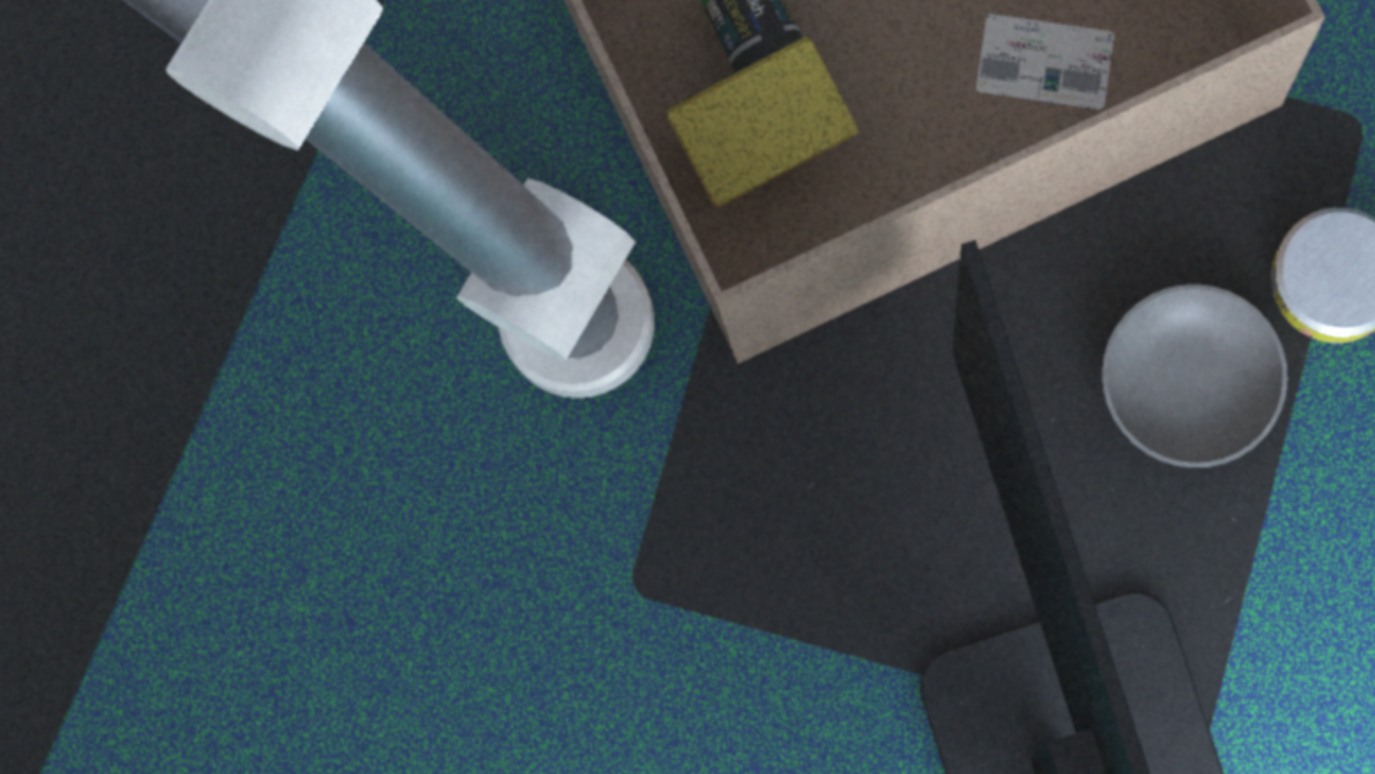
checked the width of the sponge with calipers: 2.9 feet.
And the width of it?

About 0.2 feet, going by the photo. Is 2.9 feet a typo?

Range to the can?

6.6 feet

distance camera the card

6.8 feet

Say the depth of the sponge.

6.5 feet

